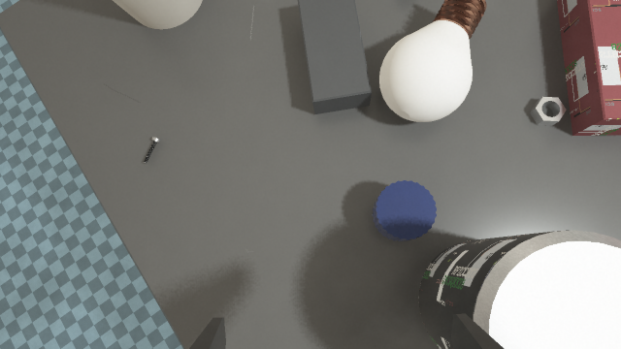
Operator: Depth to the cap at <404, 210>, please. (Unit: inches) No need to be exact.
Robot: 9
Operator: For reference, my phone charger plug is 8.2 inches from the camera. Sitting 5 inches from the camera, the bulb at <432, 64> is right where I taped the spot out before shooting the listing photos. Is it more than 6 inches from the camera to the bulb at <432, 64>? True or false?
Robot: False.
